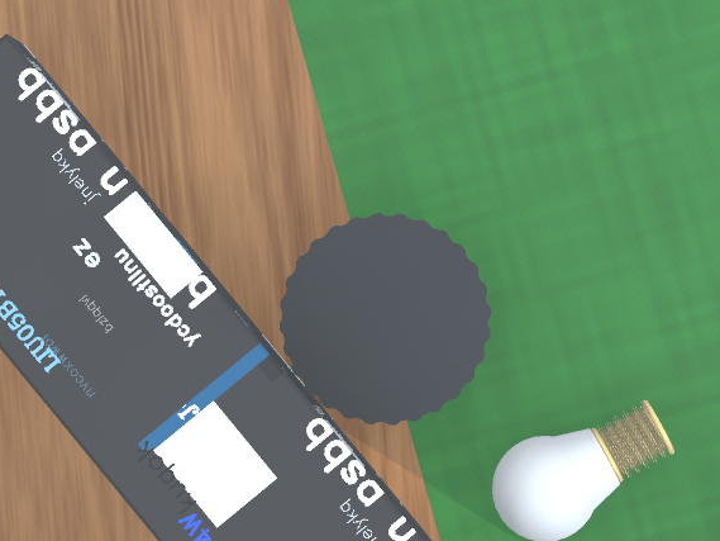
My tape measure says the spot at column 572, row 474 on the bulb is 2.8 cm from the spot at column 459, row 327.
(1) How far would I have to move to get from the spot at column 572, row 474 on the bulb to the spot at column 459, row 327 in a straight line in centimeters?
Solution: 2.8 cm
